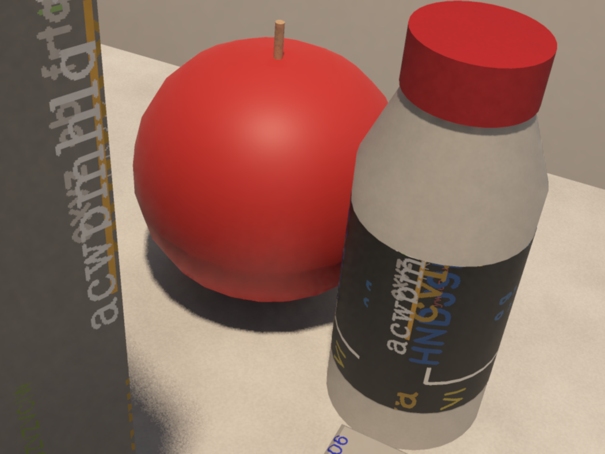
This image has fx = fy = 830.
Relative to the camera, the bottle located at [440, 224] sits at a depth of 7 inches.
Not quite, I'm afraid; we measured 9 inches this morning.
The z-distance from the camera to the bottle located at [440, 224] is 9 inches.
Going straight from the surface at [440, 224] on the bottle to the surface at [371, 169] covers 1 inch.
